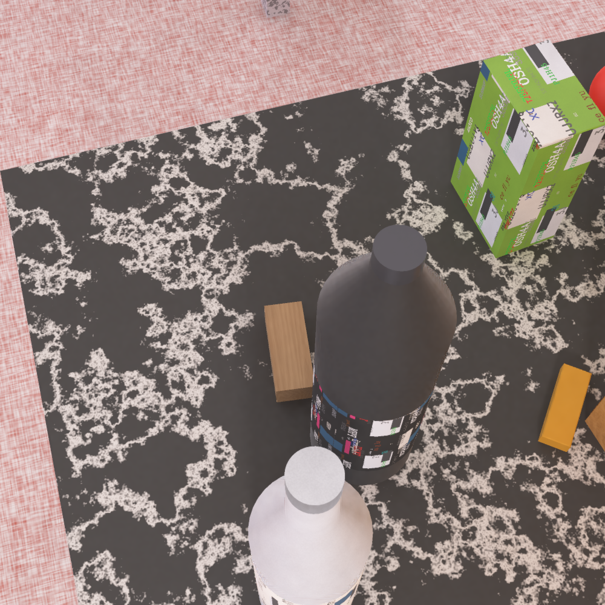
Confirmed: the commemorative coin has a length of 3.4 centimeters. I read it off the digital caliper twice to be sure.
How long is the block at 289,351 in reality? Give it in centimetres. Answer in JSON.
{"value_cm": 8.6}

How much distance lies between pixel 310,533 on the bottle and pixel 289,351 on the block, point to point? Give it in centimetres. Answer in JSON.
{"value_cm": 30.2}

